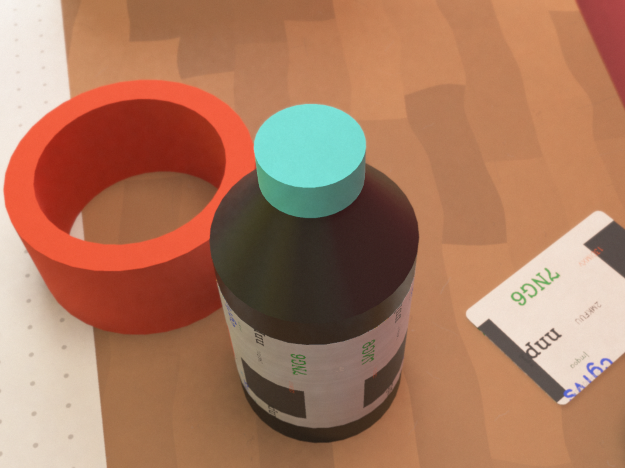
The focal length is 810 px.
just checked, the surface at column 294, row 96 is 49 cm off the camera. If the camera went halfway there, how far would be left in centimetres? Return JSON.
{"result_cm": 24.5}

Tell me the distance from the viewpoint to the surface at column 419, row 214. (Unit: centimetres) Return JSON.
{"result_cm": 43.5}

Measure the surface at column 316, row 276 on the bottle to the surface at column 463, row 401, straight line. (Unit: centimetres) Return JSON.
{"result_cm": 13.9}

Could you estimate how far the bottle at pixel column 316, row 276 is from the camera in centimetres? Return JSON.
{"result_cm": 26.8}

